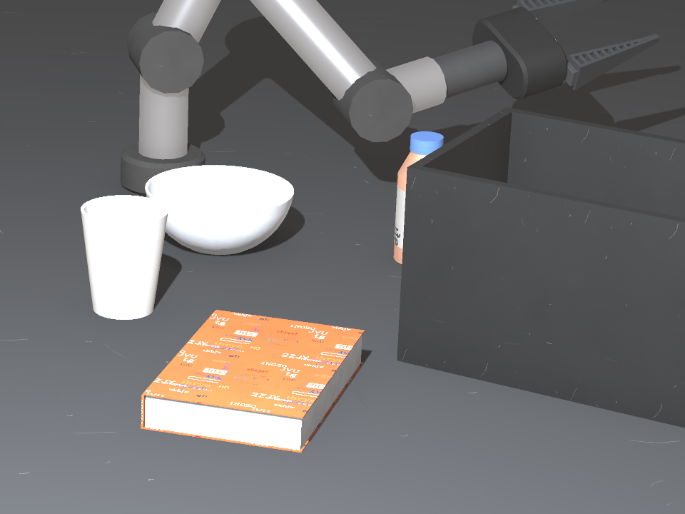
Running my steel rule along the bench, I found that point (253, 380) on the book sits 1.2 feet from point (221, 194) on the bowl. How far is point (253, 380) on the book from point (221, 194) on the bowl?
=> 1.2 feet.
